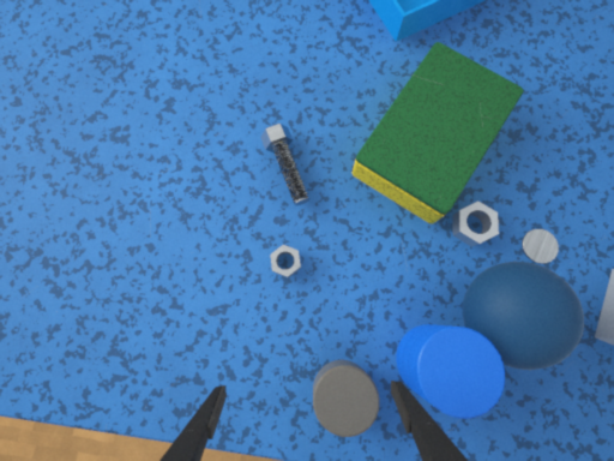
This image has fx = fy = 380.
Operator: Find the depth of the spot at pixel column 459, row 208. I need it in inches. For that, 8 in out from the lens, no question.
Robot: 8
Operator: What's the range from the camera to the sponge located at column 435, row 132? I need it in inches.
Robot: 7.4
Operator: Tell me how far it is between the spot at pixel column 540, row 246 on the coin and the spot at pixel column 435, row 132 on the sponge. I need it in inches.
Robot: 3.2
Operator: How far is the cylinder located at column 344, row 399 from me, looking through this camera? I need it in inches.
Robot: 6.4
